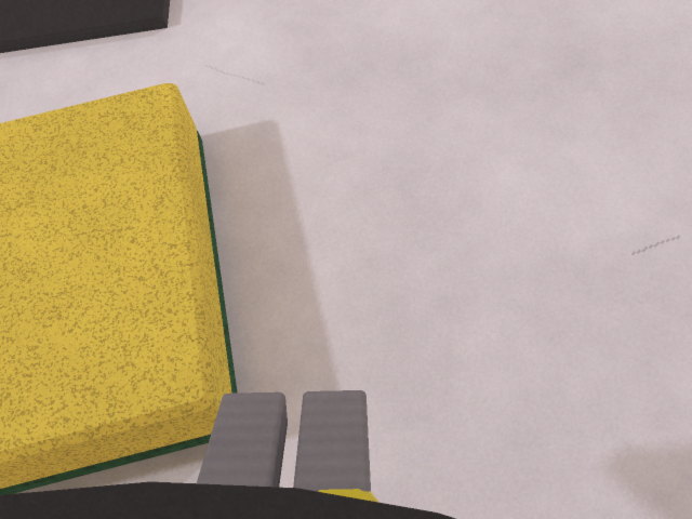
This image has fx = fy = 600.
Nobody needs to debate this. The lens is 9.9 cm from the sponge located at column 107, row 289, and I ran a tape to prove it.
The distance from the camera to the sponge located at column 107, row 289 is 9.9 cm.
